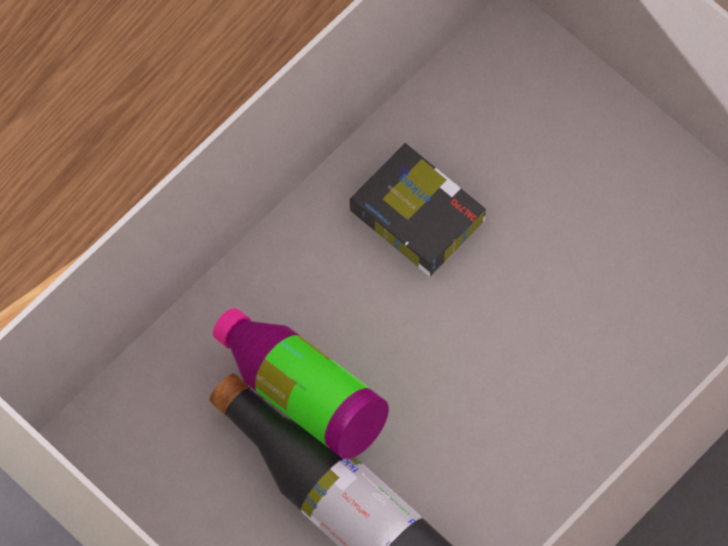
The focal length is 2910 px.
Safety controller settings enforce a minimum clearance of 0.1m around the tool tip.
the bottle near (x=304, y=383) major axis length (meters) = 0.16
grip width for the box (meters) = 0.09
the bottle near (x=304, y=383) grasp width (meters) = 0.05
